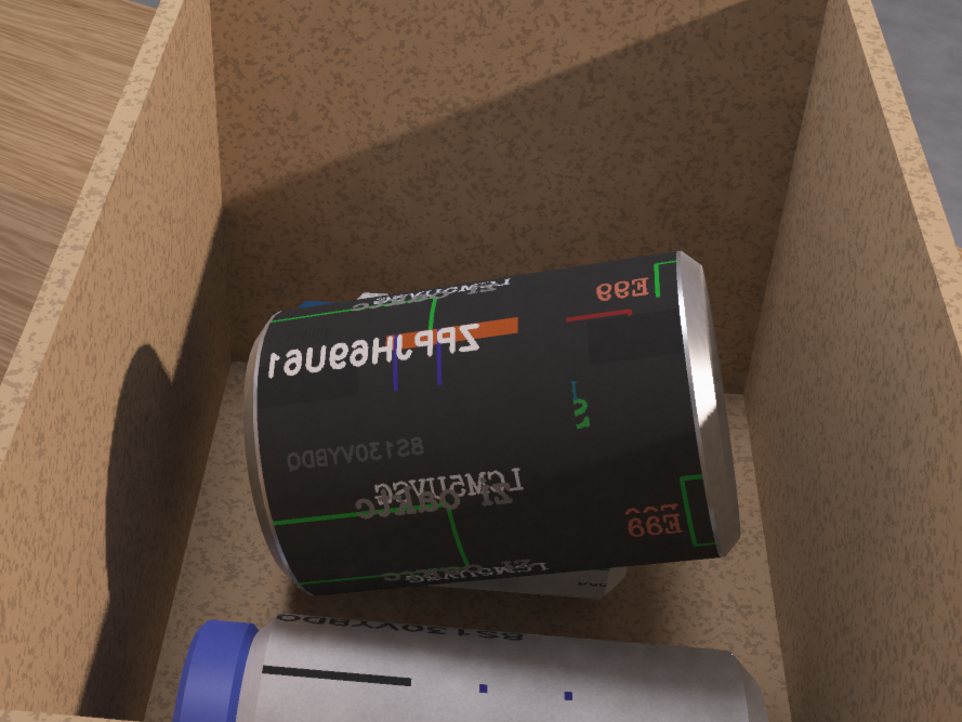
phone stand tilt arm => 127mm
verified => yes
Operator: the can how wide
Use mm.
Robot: The can: about 71mm.
